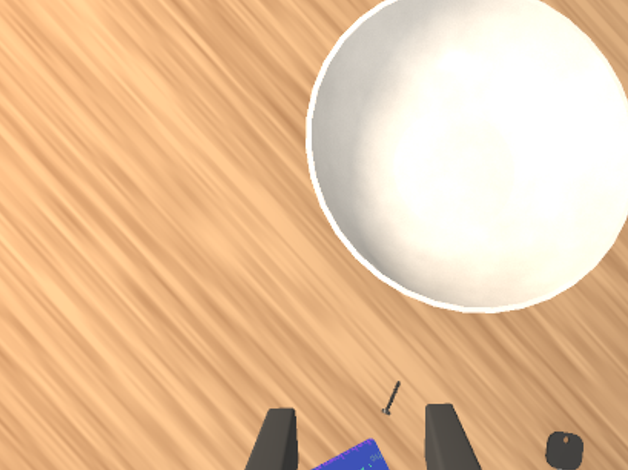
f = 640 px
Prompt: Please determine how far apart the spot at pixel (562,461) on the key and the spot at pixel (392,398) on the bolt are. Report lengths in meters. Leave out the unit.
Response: 0.112

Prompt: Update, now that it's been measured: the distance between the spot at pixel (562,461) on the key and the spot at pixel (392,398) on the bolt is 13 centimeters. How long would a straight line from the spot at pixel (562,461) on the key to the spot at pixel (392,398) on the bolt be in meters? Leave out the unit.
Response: 0.13

